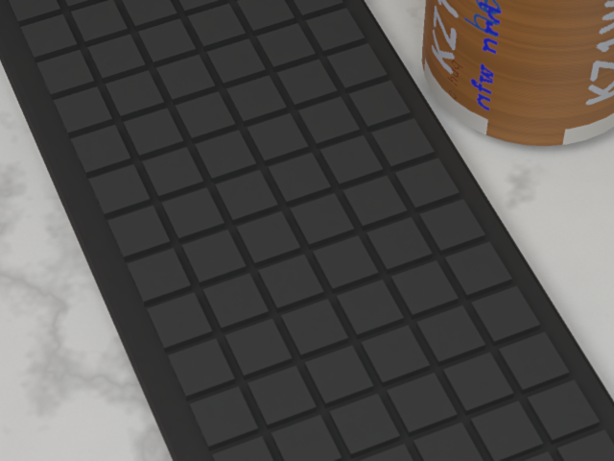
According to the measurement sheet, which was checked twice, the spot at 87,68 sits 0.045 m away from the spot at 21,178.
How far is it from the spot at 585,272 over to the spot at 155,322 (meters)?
0.143
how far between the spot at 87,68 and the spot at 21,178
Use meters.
0.045
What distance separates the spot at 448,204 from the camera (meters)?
0.571
